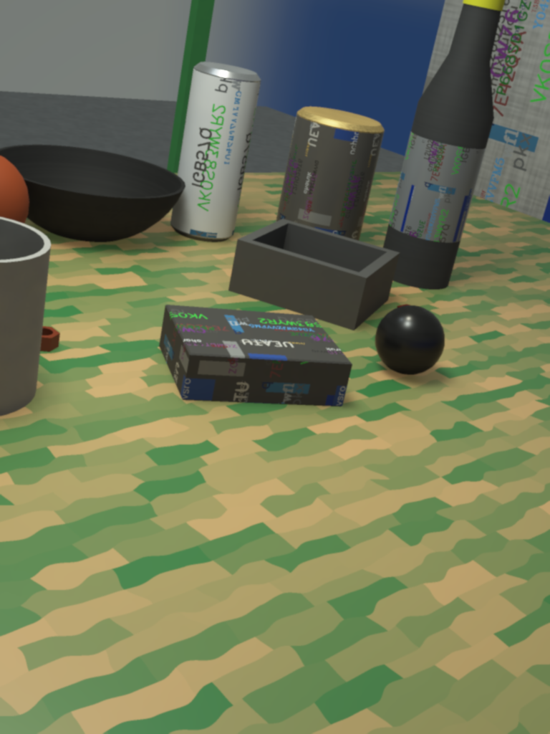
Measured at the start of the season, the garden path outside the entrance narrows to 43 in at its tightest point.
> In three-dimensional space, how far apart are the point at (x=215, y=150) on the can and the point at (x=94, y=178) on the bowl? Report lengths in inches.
roughly 4.5 in
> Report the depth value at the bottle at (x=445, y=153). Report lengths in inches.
roughly 28.8 in
